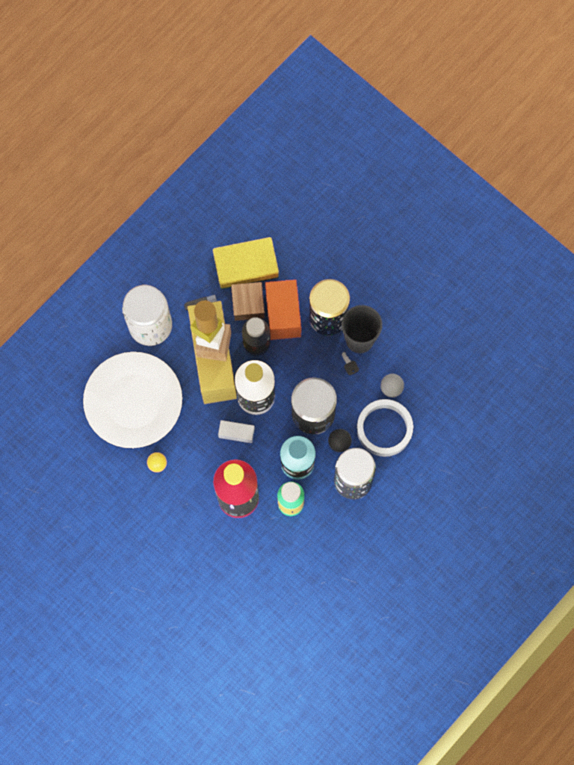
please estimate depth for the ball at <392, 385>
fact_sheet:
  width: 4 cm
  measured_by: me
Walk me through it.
True span ≈ 4.0 cm, as given
Edge pixels: (380, 385), (403, 385)
Span in the image = 403 - 380 = 23 px
Focal length ≈ 1590 px
Depth = focal length * true span / span in the image = 1590 * 4.0 / 23 = 276.5 cm
